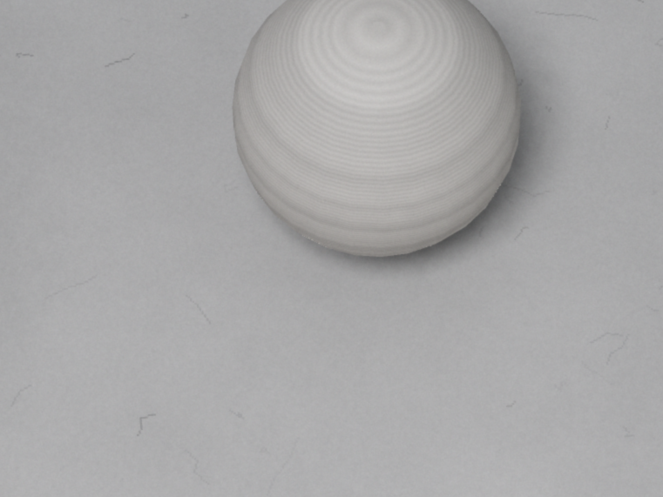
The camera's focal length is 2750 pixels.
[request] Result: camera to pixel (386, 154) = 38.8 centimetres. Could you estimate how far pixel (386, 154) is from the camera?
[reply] 38.8 centimetres.
